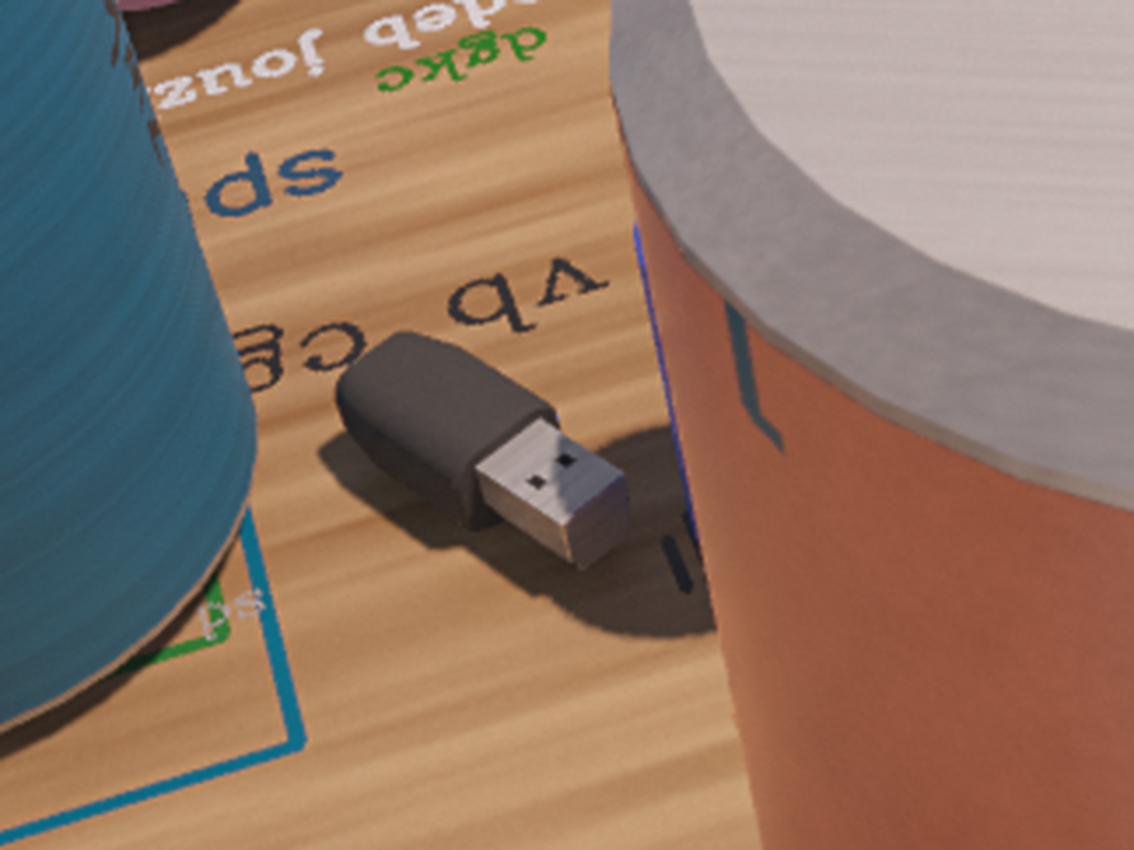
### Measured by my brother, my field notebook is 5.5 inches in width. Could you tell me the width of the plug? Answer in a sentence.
It measures about 0.5 inches.

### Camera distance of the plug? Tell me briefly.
9.7 inches.

